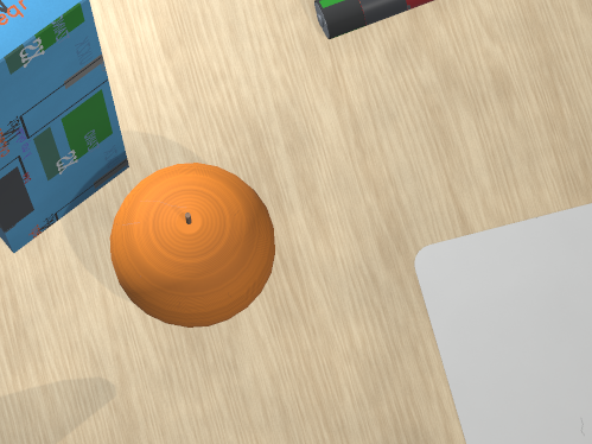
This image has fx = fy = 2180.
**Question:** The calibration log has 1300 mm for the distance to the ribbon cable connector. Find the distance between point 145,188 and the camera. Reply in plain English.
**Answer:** Along the camera's viewing axis, point 145,188 is 1022 mm out.

